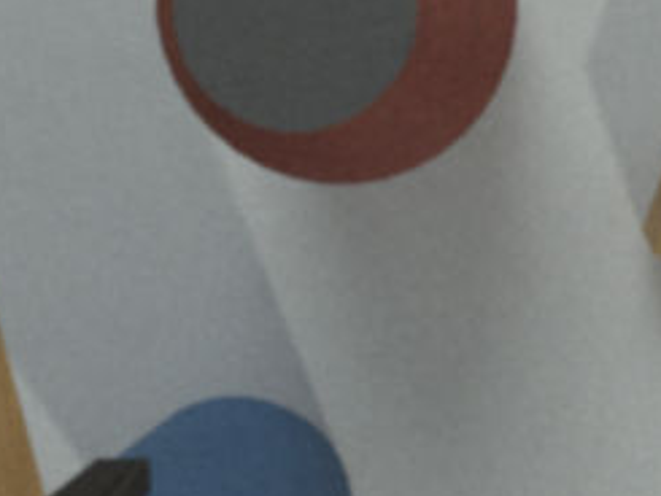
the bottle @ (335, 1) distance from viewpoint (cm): 13.8
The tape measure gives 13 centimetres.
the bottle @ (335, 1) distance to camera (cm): 13
